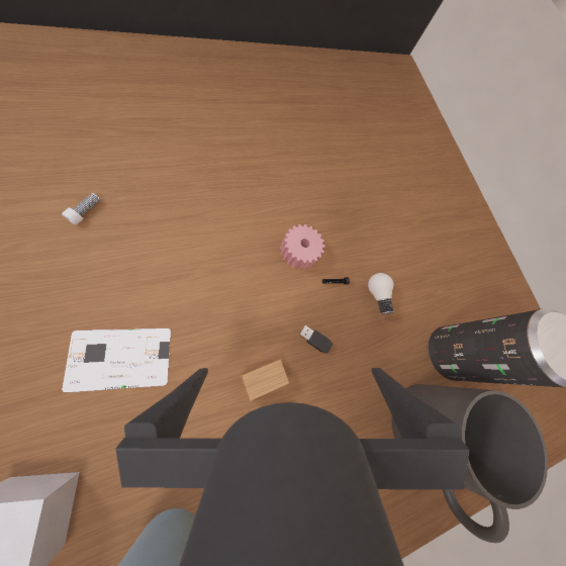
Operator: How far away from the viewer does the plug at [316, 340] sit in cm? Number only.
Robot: 29.3
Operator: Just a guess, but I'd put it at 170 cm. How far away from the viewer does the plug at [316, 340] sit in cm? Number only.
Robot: 29.3
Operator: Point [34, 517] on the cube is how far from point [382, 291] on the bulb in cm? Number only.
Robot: 34.3
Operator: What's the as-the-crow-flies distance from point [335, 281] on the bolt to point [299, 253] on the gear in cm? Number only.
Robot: 5.7
